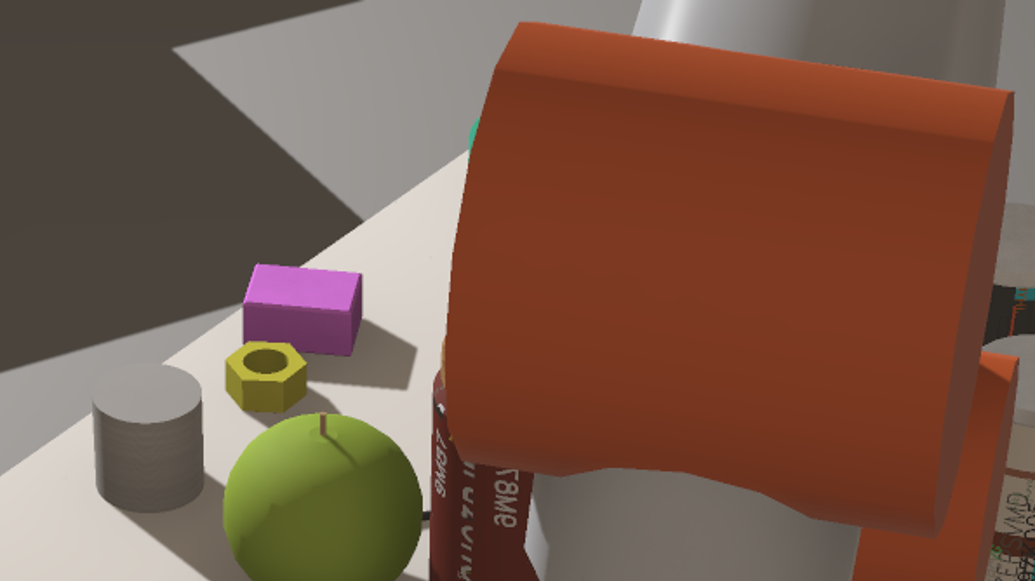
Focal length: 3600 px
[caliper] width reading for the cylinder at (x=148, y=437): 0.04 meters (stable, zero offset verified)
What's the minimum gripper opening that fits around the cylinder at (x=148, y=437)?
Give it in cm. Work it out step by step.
True size = 4.0 cm, as given
So the width is 4.0 cm.
